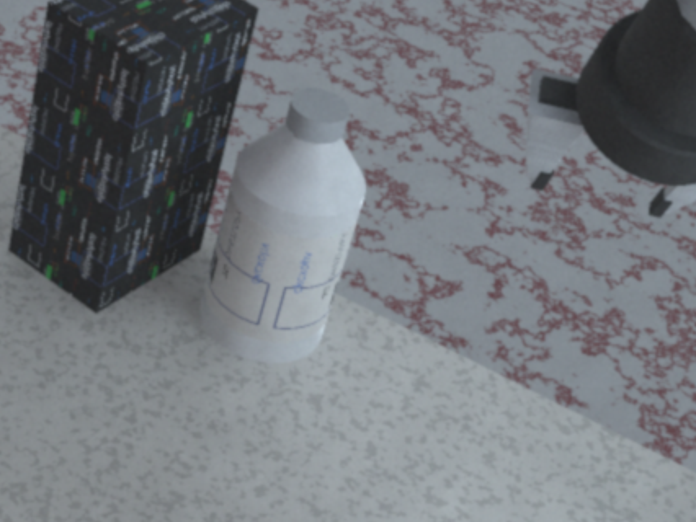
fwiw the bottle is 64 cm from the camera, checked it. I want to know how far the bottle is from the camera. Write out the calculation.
Distance = 64.0 cm (as stated)
There's nothing to calculate: the depth is 64.0 cm.
